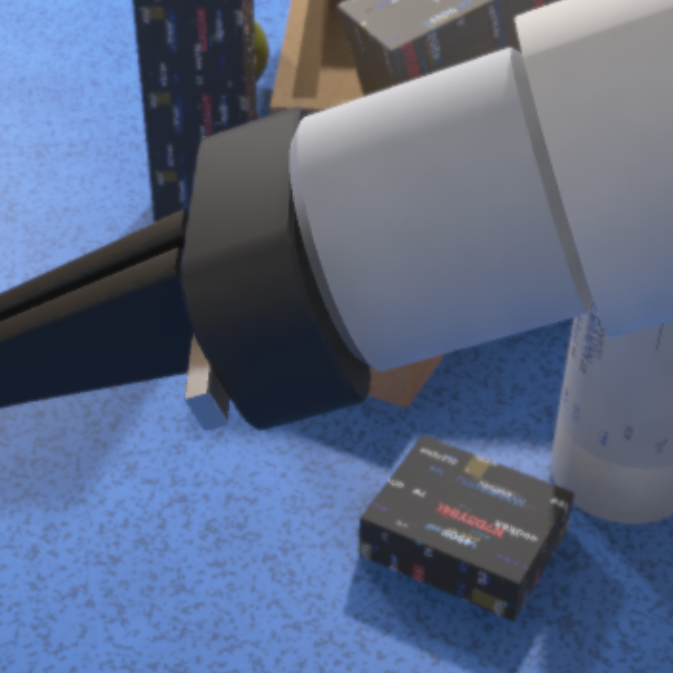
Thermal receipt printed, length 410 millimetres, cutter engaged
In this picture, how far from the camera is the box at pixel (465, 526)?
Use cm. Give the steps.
True size ≈ 8.8 cm
Endpoints: (383, 488), (549, 559)
Apparent size = sqrt((549 - 383)^2 + (559 - 488)^2) = 181 px
Focal length ≈ 1290 px
Depth = focal length * true size / apparent size = 1290 * 8.8 / 181 = 62.7 cm
